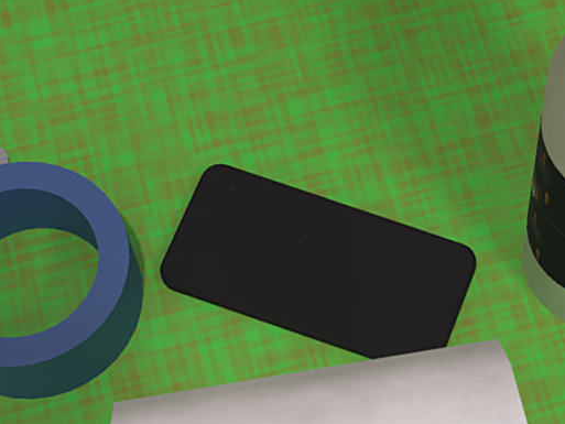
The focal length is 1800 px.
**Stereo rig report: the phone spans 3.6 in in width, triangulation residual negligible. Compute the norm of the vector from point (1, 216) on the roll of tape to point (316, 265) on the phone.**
It comes to 8 in.

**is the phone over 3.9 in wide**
Nope.

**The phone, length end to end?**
It's 7.5 in long.

